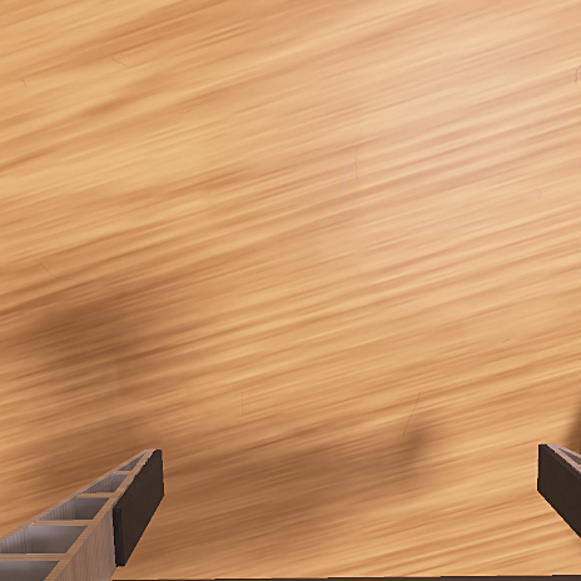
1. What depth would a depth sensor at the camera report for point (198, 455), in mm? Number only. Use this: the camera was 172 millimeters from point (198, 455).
172
